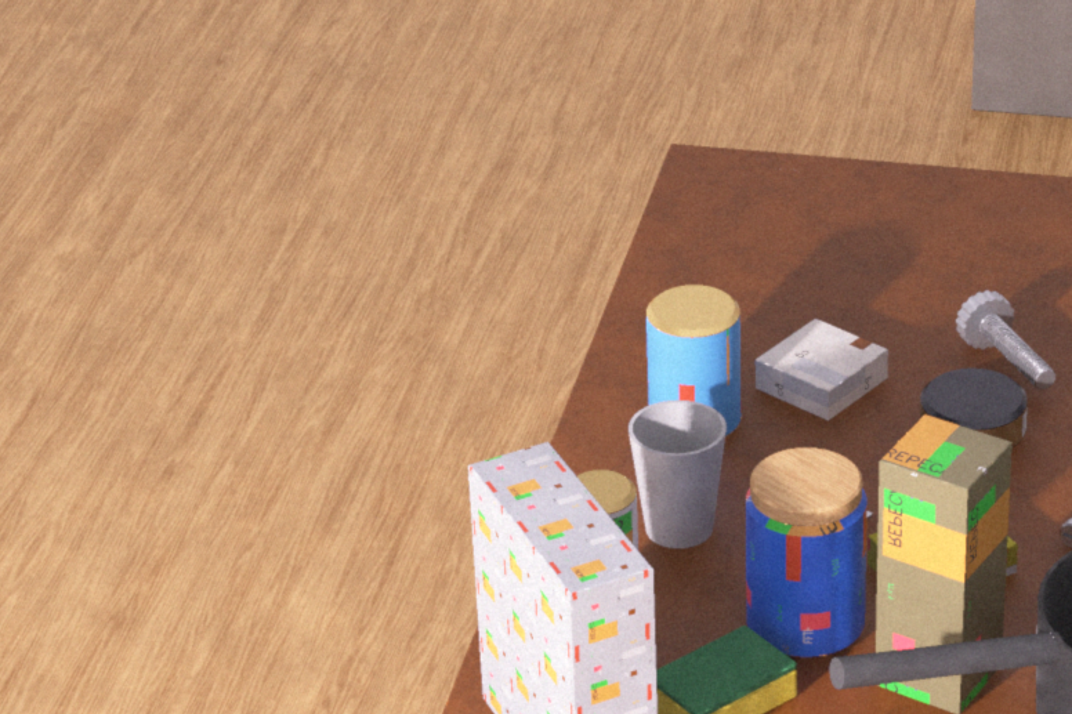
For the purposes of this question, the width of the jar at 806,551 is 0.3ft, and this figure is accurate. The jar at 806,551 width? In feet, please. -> I'll go with the given 0.3ft.
